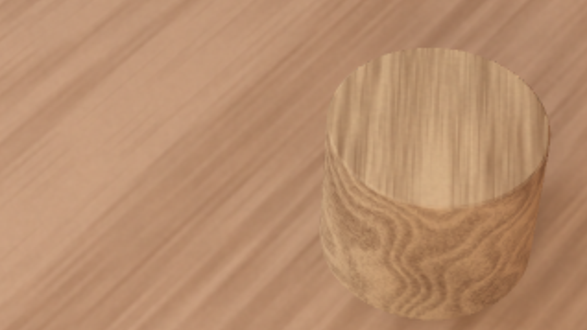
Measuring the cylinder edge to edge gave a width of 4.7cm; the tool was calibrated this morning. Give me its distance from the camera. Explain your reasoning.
Actual size ≈ 4.7 cm (as stated)
Edges: (324, 176), (540, 190)
Size in the image = √((540 − 324)² + (190 − 176)²) = 216 px
Focal length ≈ 2090 px
Depth = focal length × actual size / size in the image = 2090 × 4.7 / 216 = 45.5 cm
